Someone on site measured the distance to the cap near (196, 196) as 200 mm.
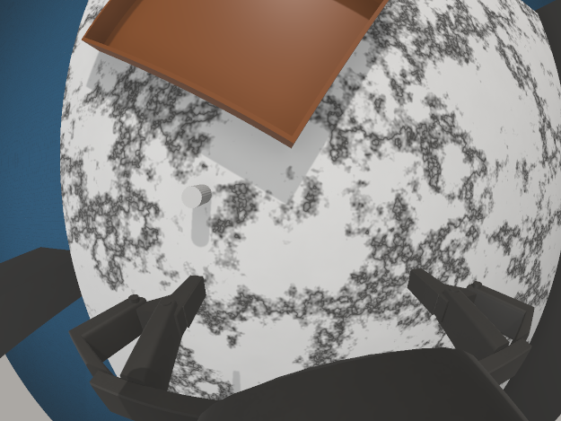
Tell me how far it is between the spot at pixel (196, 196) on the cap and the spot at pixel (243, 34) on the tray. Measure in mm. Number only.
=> 176
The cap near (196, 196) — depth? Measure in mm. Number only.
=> 200
